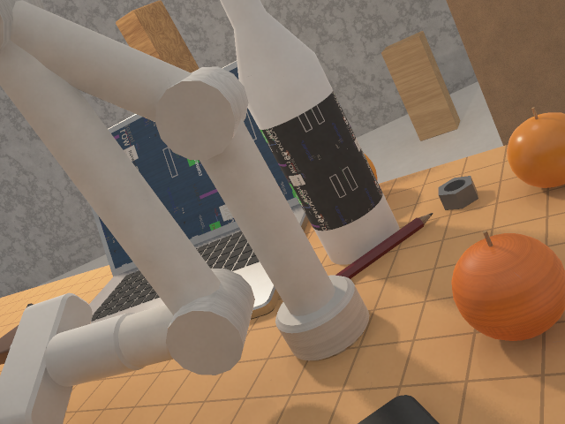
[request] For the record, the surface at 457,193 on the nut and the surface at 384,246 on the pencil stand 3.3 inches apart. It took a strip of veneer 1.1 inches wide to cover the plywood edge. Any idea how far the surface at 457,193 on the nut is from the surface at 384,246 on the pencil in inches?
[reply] 3.3
